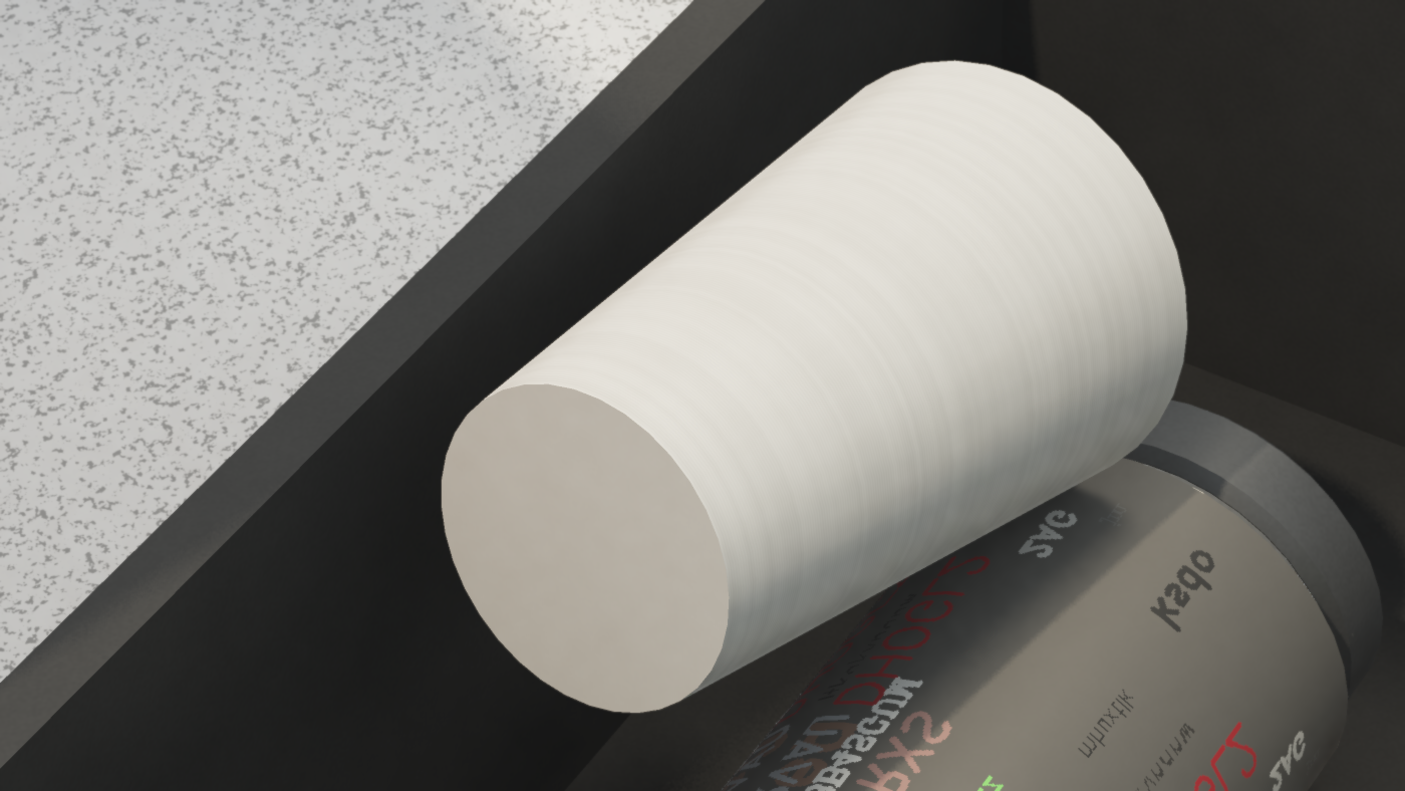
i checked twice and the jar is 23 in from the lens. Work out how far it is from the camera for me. 23 in.
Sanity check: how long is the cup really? 4.5 in.
